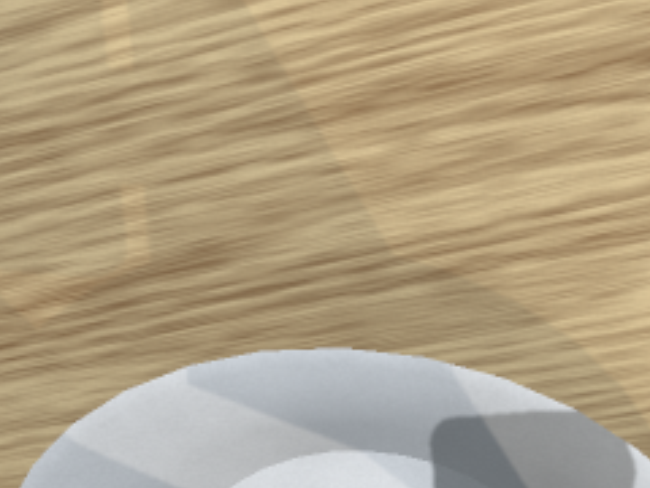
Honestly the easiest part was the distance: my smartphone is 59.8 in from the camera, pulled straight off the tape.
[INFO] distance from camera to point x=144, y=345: 6.3 in
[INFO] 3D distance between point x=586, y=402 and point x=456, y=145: 2.1 in
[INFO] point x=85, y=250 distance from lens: 6 in
